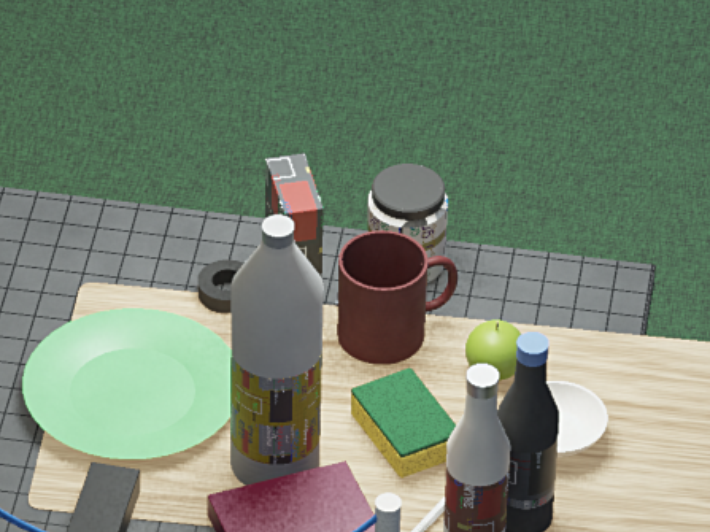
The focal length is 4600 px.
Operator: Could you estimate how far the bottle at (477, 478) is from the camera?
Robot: The camera is 433 centimetres from the bottle at (477, 478).
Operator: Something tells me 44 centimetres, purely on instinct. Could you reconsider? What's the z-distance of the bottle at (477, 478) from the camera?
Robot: Roughly 433 centimetres from the viewpoint.
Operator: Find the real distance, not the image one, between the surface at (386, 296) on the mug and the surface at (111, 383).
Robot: Estimated: 29 centimetres.
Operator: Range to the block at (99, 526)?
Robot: The depth is 441 centimetres.
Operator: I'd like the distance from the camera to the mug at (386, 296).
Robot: Approximately 456 centimetres.
